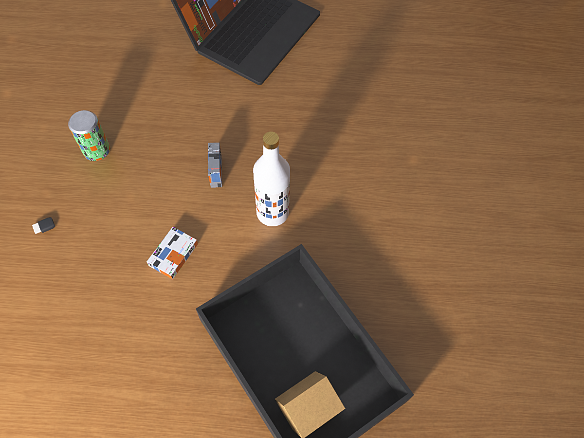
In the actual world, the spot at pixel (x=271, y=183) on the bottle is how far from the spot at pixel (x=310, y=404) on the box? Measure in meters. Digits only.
0.435
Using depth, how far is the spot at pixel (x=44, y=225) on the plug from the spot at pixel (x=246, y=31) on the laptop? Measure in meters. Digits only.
0.734
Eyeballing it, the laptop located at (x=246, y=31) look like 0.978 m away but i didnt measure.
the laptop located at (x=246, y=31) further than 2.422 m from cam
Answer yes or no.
No
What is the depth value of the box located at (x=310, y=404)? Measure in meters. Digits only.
1.134
